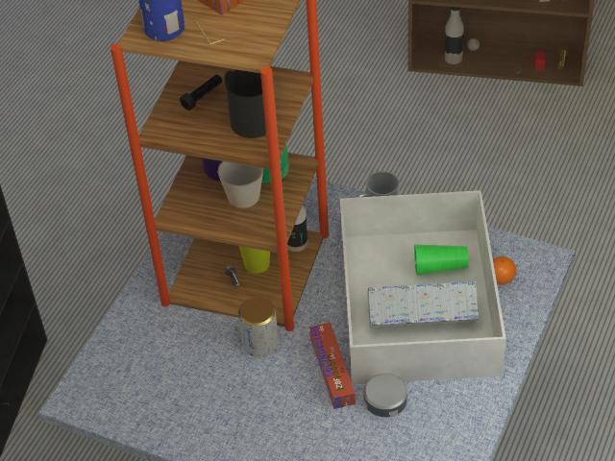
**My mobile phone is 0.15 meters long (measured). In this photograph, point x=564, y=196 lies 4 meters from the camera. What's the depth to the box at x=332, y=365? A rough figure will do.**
2.6 meters.

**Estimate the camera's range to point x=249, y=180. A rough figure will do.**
2.6 meters.

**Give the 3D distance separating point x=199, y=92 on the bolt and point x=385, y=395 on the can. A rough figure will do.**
0.7 meters.

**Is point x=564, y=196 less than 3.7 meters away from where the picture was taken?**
No.

